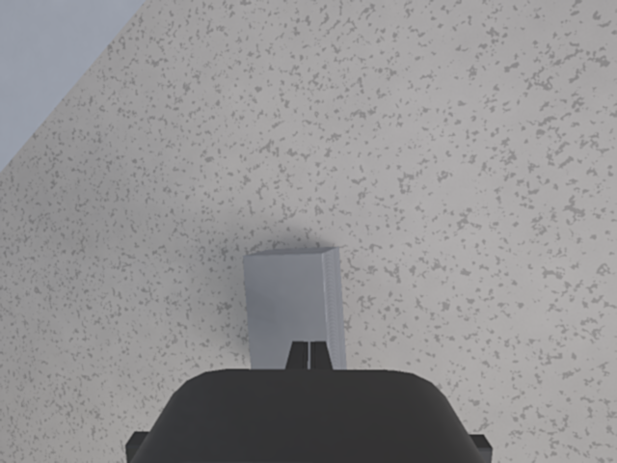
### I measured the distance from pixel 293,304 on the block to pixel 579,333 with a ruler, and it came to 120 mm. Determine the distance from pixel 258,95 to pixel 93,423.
about 239 mm

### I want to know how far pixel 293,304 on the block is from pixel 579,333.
120 mm

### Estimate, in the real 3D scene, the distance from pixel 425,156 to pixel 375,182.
about 25 mm

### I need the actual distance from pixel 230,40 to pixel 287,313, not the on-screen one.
about 146 mm

